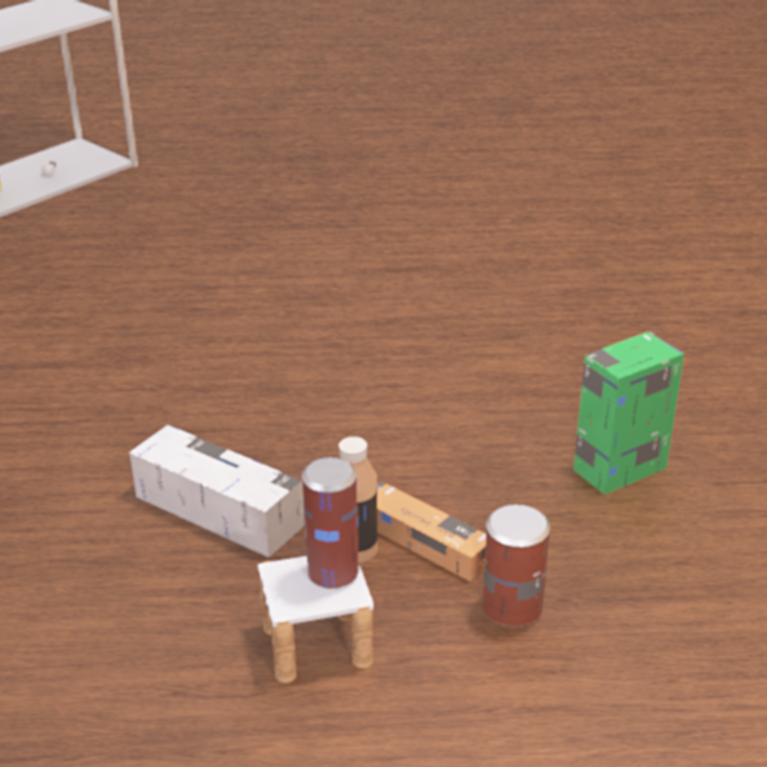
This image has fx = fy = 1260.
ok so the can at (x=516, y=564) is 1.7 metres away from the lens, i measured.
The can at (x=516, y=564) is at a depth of 1.7 metres.
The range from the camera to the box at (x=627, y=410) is 1.94 metres.
